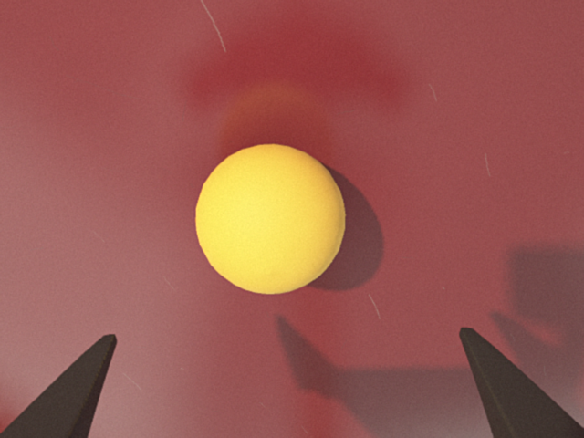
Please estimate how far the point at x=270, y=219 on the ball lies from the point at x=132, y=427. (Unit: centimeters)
24.5 centimeters
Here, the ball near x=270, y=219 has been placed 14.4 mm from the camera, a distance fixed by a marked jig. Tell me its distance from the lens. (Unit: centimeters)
About 14.4 centimeters, going by the photo. Is 14.4 mm a typo?
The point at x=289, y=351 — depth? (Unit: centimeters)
26.3 centimeters
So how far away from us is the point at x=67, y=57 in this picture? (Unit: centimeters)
16.2 centimeters
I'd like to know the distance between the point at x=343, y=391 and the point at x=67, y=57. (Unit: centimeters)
23.3 centimeters
